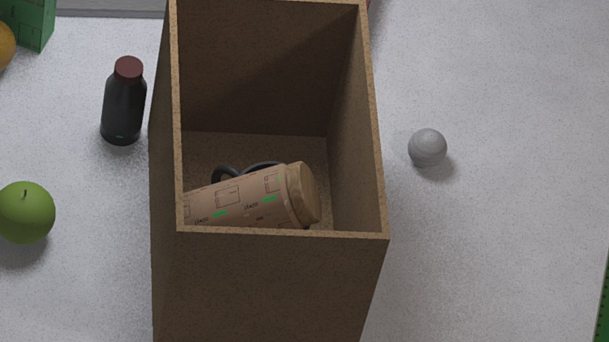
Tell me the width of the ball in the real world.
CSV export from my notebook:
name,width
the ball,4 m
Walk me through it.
4 m can't be right, so I'll go by the picture.
Distance ≈ 245.2 cm
Endpoints: (407, 147), (446, 147)
Size in pixels = 446 − 407 = 39 px
Focal length ≈ 2290 px
True size = distance × size in pixels ÷ focal length = 245.2 × 39 ÷ 2290 = 4.2 cm
